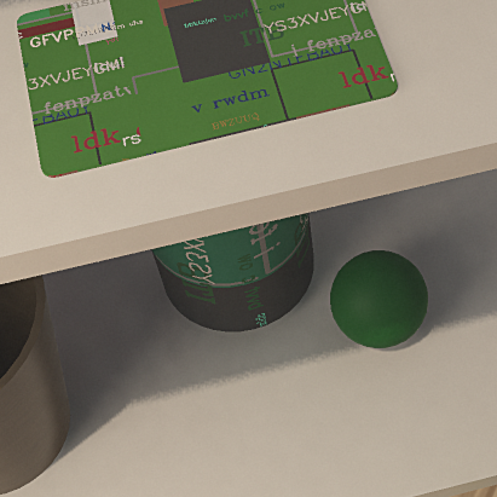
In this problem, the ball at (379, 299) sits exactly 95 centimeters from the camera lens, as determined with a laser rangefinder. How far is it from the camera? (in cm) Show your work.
Distance: about 95.0 cm (given)
No estimate is needed, so the answer is 95.0 cm.
